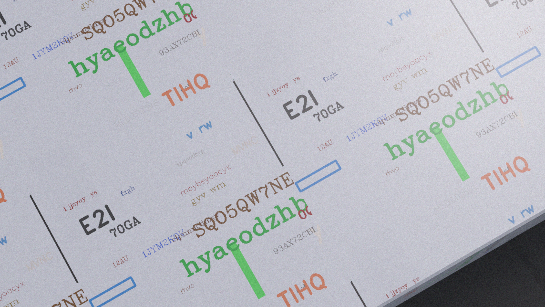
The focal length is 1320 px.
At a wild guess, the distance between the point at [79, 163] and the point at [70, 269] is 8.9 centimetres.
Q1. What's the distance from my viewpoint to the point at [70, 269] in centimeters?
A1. The camera depth at the point at [70, 269] is 36.1 centimetres.

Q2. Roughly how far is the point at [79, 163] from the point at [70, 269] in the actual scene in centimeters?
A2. The direct distance between the point at [79, 163] and the point at [70, 269] works out to 3 centimetres.

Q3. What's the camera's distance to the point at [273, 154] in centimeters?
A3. The depth of the point at [273, 154] is 36.6 centimetres.

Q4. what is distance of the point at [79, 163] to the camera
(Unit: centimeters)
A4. Seen from the camera, the point at [79, 163] lies at a depth of 36.6 centimetres.

